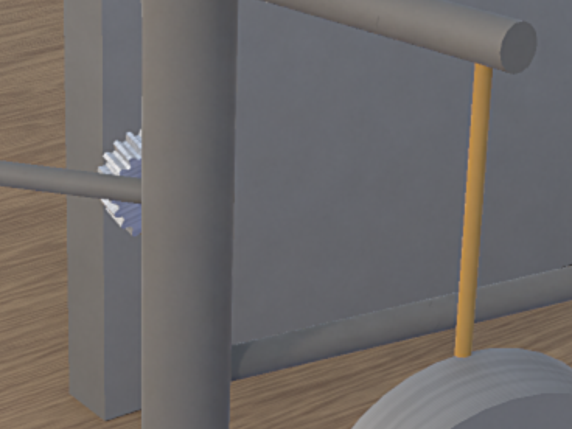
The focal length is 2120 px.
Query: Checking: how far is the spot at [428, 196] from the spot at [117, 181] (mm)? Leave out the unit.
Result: 1962
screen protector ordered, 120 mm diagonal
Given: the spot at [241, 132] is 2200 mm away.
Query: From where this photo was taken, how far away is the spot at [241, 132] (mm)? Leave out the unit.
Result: 2200
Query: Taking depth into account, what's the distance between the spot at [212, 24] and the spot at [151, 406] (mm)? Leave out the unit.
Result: 93
